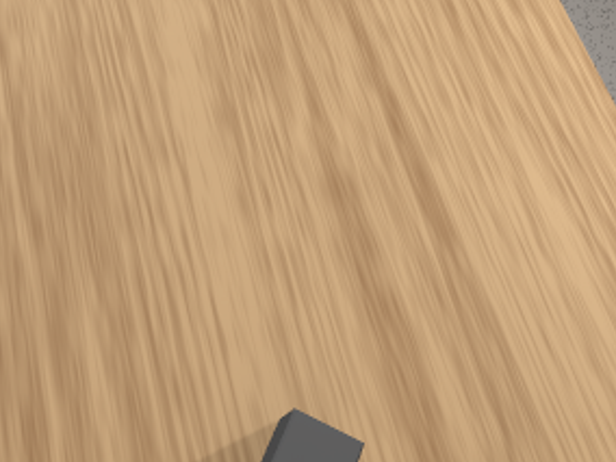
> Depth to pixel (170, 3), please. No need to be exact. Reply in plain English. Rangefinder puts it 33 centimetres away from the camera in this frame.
The stated value is 33 centimetres.
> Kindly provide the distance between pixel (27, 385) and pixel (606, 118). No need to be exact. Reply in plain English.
I get 35 centimetres.
